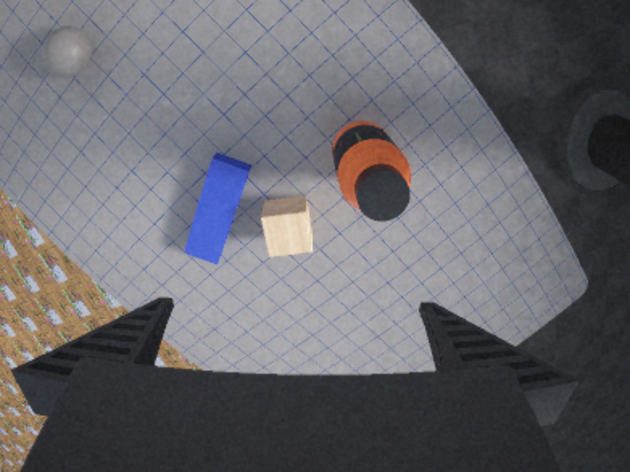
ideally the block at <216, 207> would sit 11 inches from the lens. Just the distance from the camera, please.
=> about 12.4 inches
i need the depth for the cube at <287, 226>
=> about 12 inches
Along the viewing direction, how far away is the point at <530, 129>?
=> about 12.1 inches
